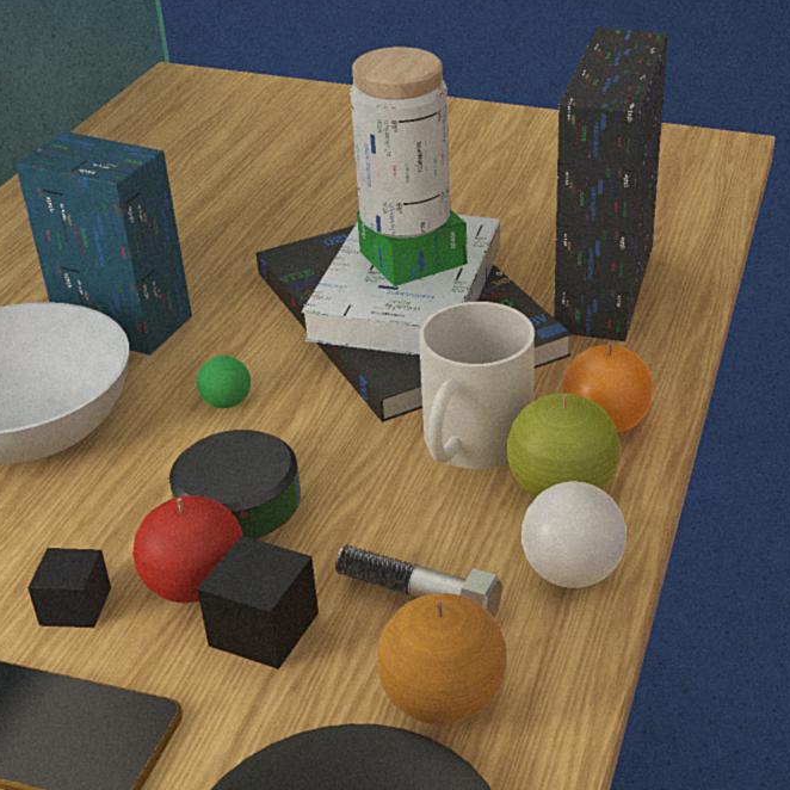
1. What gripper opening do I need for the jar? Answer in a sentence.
The true width of the jar is 7 centimetres.
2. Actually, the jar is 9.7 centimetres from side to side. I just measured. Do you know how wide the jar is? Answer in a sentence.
The width across the jar works out to 9.7 centimetres.
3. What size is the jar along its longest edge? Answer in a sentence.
Along its longest axis, the jar measures 19.7 centimetres.
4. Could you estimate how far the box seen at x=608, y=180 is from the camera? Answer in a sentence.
The z-distance from the camera to the box seen at x=608, y=180 is 136 centimetres.
